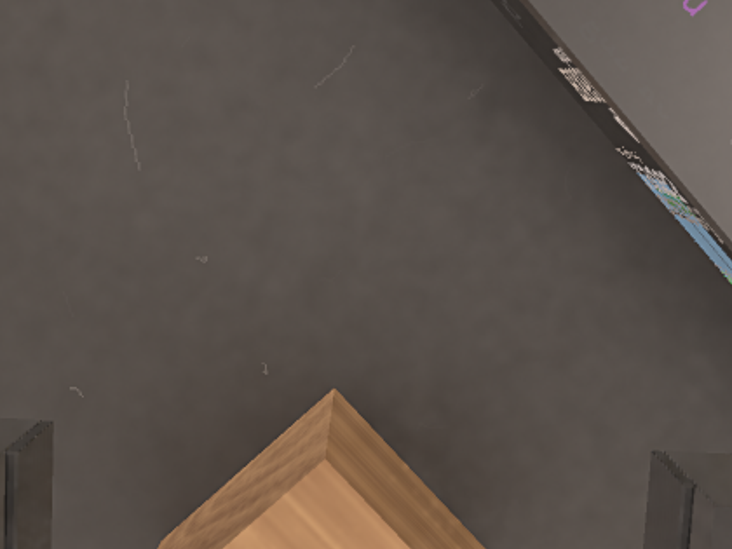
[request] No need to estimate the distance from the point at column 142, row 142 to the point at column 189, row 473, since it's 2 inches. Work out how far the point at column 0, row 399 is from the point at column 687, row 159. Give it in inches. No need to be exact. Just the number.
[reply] 4
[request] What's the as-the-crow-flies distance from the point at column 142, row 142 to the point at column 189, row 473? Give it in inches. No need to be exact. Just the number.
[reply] 2
